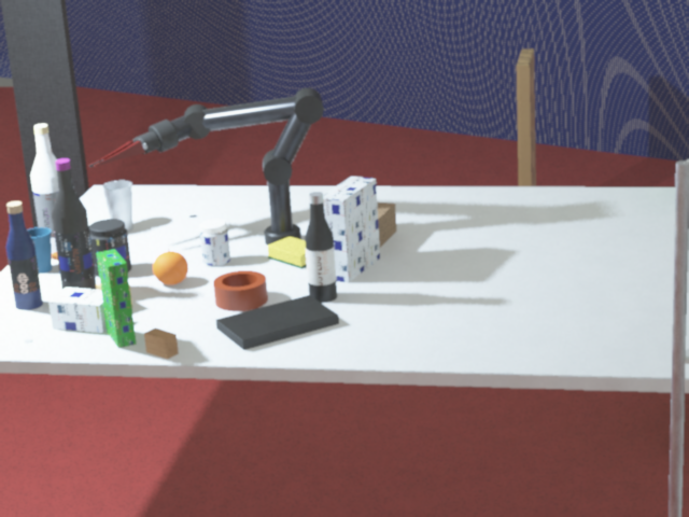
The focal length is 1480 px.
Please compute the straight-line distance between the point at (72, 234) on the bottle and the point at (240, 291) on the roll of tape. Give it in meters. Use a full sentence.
A straight line from the point at (72, 234) on the bottle to the point at (240, 291) on the roll of tape would be 0.39 m long.
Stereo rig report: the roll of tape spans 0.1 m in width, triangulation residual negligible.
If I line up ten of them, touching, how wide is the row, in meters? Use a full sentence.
That comes to 1 m.
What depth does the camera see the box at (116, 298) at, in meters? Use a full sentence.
The depth of the box at (116, 298) is 2.7 m.
